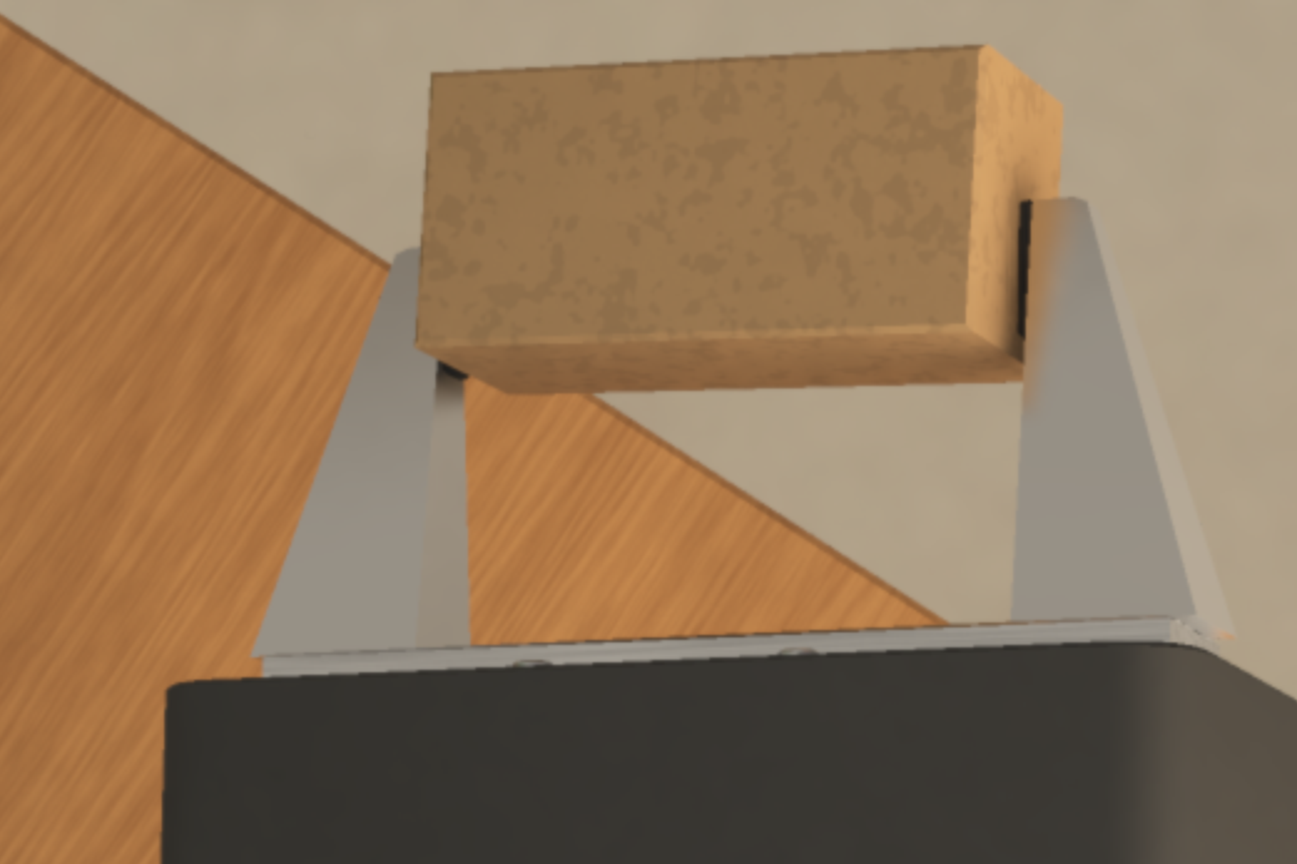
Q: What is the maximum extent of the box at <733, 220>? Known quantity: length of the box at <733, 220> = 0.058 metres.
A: 0.058 metres
